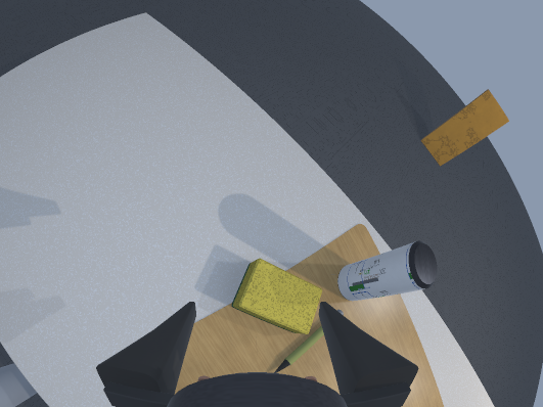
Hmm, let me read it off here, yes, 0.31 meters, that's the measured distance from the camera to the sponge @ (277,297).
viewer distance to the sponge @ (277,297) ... 0.31 meters
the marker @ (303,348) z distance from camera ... 0.32 meters
